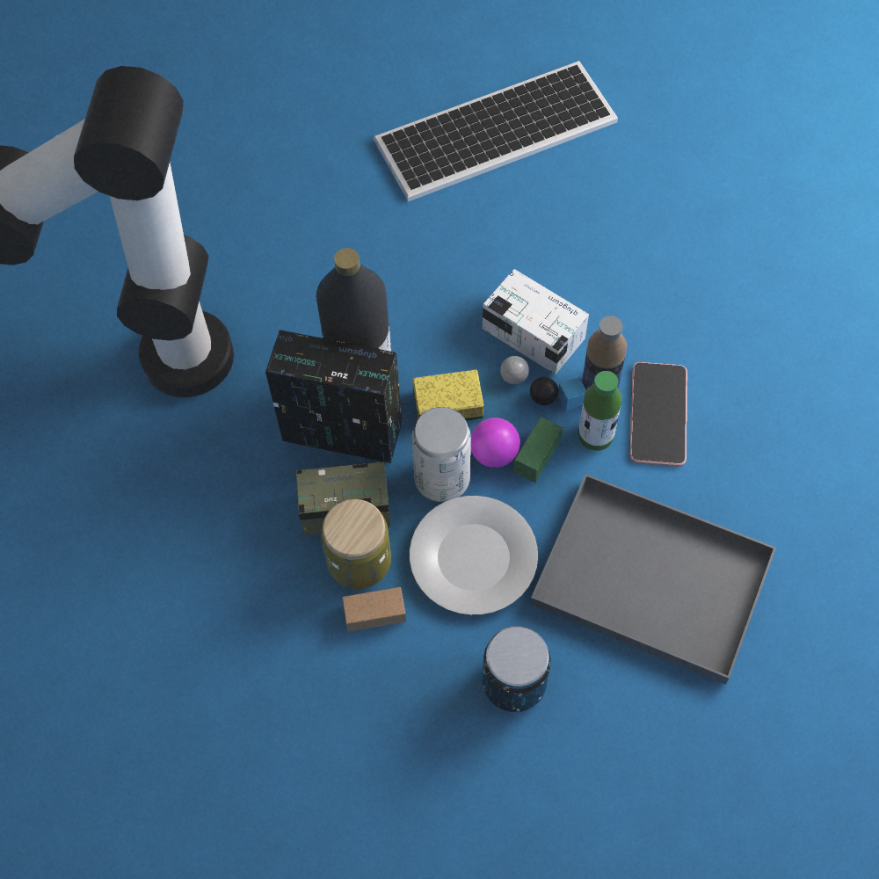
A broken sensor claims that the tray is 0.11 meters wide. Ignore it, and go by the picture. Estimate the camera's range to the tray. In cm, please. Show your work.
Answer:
Physical size ≈ 26.7 cm
Endpoints: (557, 538), (751, 616)
Apparent size = √((751 − 557)² + (616 − 538)²) = 209 px
Focal length ≈ 1360 px
Distance from the camera = focal length × physical size / apparent size = 1360 × 26.7 / 209 = 173.7 cm
